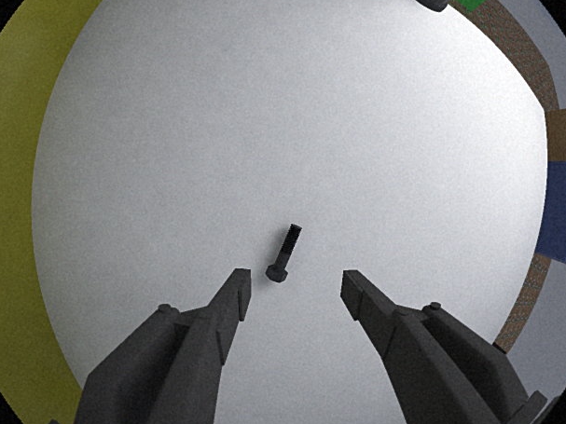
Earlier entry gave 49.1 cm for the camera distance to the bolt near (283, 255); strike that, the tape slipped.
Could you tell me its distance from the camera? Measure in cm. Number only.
19.4

